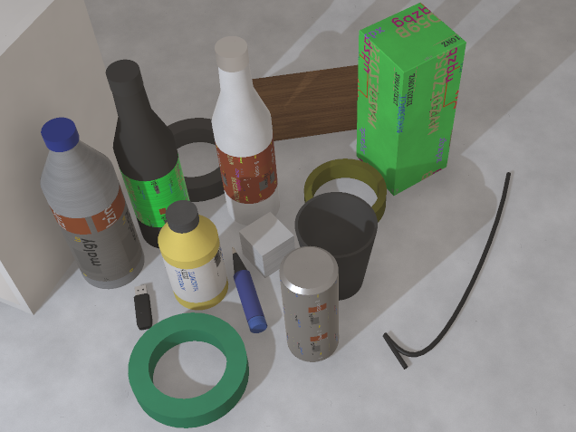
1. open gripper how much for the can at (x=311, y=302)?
0.051 m
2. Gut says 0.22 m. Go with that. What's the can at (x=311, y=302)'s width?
0.051 m
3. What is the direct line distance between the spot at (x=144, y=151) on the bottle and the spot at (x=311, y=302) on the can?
0.222 m
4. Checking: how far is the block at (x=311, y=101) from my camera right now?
0.955 m
